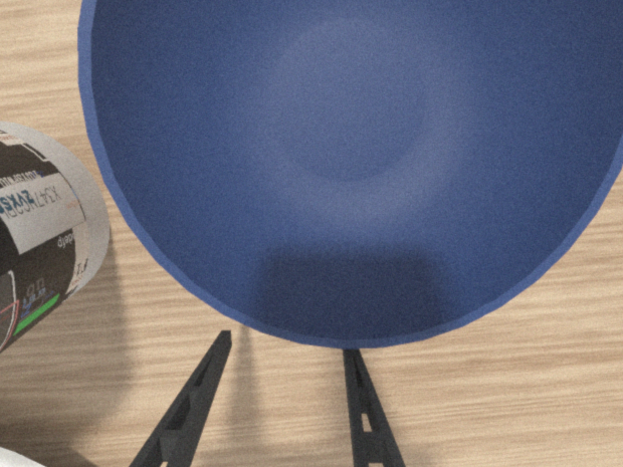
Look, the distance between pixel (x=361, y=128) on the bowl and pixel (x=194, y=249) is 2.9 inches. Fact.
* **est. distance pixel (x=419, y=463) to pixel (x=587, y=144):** 6.5 inches
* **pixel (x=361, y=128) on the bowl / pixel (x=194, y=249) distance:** 2.9 inches
